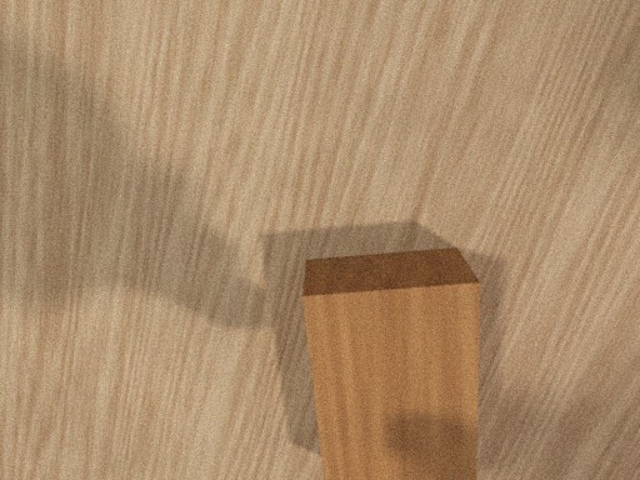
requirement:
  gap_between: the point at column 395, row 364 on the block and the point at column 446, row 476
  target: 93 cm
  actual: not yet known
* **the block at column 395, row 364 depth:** 15.4 cm
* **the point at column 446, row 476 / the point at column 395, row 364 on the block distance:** 4.9 cm
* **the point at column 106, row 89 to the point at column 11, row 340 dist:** 10.3 cm
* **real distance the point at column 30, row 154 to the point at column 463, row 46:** 14 cm
